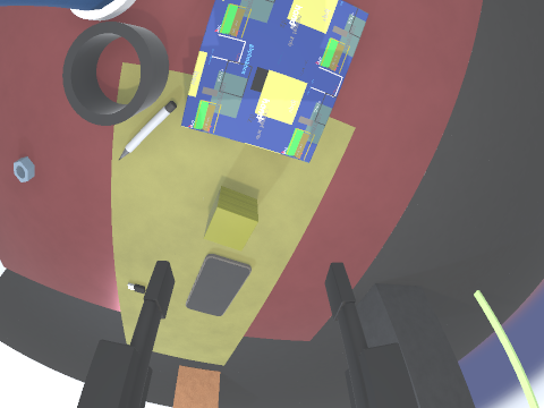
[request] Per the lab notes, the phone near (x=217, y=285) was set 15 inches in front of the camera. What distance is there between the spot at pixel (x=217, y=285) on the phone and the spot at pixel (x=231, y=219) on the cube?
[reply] Approx. 6 inches
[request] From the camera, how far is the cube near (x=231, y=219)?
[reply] Approx. 11 inches
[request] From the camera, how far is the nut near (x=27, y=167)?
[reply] Approx. 9 inches
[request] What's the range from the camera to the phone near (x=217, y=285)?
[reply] 15 inches
